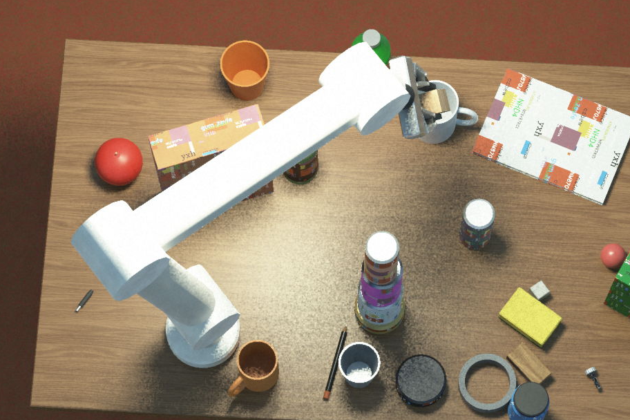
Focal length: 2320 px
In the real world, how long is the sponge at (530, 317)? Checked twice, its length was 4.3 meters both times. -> Roughly 0.09 meters. The 4.3 meters figure must have the wrong number or unit.
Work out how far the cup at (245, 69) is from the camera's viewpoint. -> 4.08 meters
